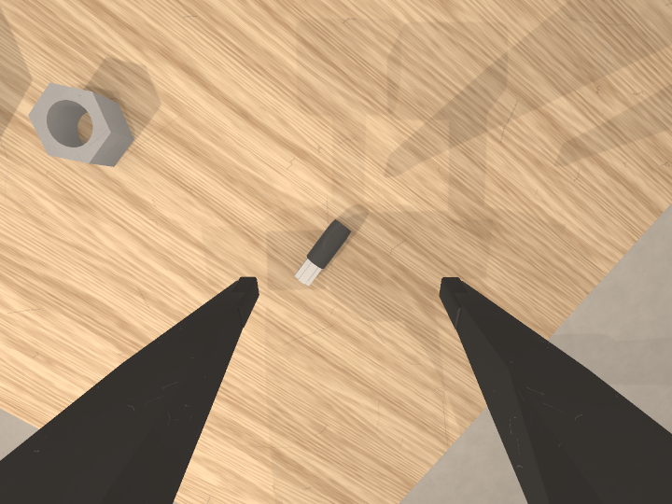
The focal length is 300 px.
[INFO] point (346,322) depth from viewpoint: 21.1 cm
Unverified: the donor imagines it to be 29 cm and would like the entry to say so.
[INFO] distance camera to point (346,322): 21.1 cm
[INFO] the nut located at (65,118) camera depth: 17.3 cm
